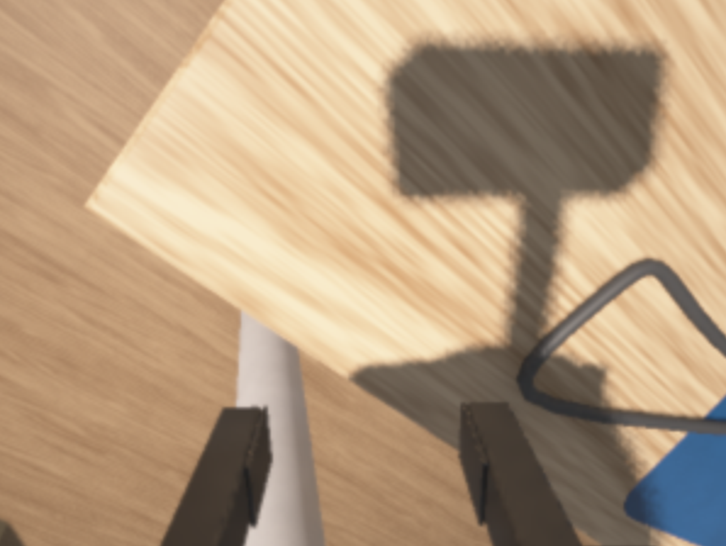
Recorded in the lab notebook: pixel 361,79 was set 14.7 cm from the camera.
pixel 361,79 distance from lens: 14.7 cm.
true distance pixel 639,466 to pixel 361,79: 19.7 cm.
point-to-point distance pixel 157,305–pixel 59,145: 32.5 cm.
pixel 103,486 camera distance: 115.3 cm.
